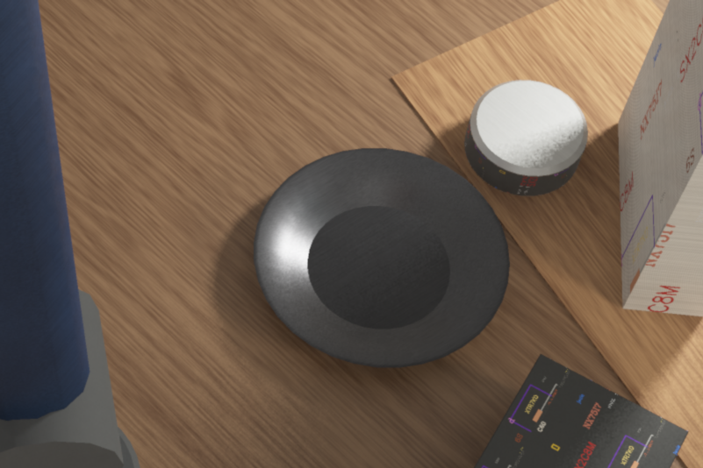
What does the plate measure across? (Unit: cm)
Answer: 17.8 centimetres
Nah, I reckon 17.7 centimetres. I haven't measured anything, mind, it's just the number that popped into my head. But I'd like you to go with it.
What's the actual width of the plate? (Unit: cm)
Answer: 17.8 centimetres
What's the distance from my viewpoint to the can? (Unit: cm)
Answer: 111.2 centimetres
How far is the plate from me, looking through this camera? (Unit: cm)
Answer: 110.2 centimetres
